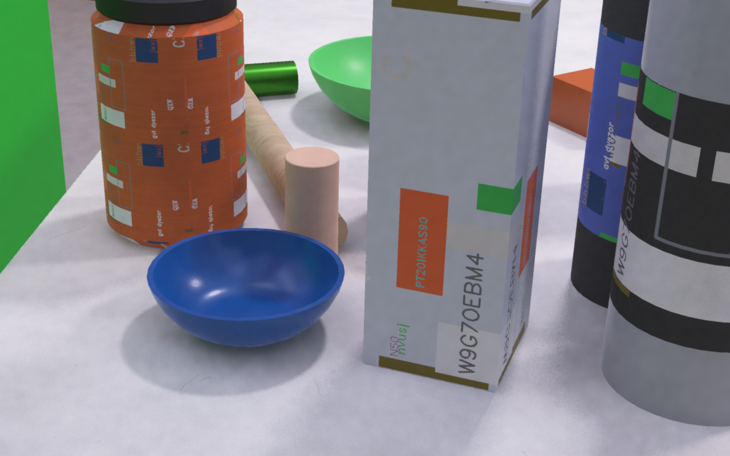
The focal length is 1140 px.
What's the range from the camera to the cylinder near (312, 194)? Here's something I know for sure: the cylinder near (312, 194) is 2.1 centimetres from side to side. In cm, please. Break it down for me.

True span ≈ 2.1 cm (from the question)
Opposite edges: (285, 200), (338, 200)
Span in pixels = 338 - 285 = 53 px
Distance = focal length * true span / span in pixels = 1140 * 2.1 / 53 = 45.2 cm
